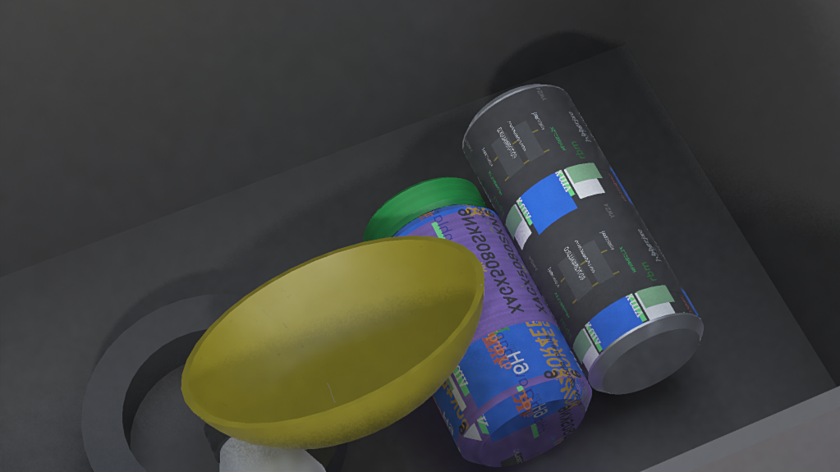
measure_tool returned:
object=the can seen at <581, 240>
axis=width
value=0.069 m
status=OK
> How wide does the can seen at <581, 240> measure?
0.069 m.
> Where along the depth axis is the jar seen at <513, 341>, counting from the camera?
1.12 m.
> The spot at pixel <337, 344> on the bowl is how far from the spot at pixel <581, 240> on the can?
0.145 m.
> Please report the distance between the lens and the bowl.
1.131 m.
